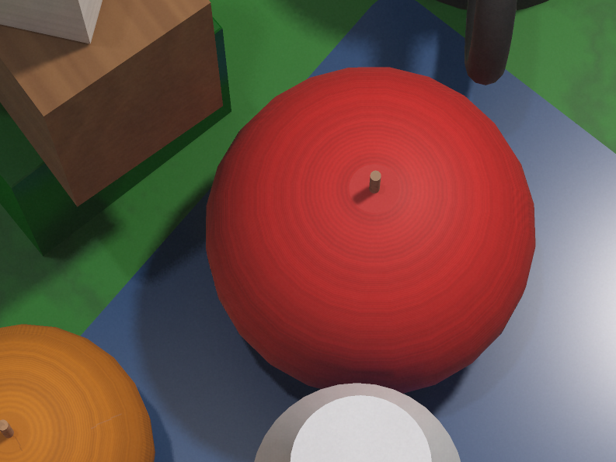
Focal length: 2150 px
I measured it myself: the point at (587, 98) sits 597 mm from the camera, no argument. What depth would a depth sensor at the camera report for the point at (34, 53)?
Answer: 458 mm
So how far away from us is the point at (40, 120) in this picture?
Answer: 466 mm
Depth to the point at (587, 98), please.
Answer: 597 mm
